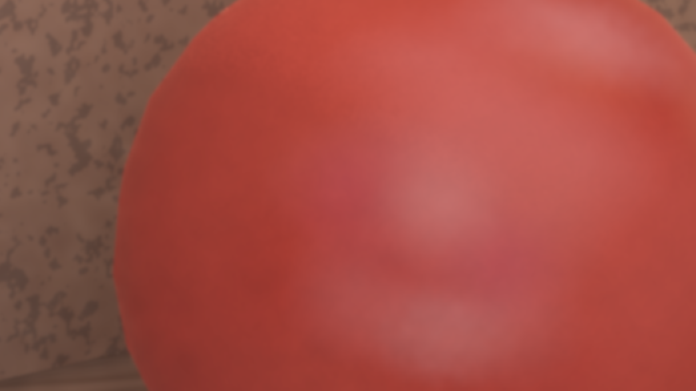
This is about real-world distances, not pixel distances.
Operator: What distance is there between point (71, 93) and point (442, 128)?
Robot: Approximately 2.9 inches
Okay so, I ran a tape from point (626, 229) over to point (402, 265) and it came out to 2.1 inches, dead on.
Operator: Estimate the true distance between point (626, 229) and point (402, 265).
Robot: 2.1 inches
